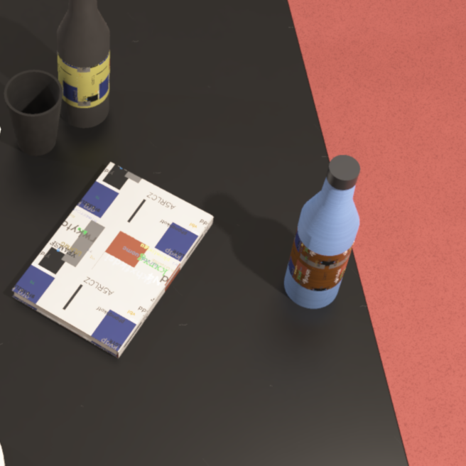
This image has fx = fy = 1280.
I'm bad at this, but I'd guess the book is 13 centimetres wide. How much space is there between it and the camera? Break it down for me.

True size: about 14.1 cm
Endpoints: (64, 222), (164, 292)
Size in pixels = sqrt((164 - 64)^2 + (292 - 222)^2) = 122 px
Distance from the camera = focal length * true size / size in pixels = 1280 * 14.1 / 122 = 147.9 cm
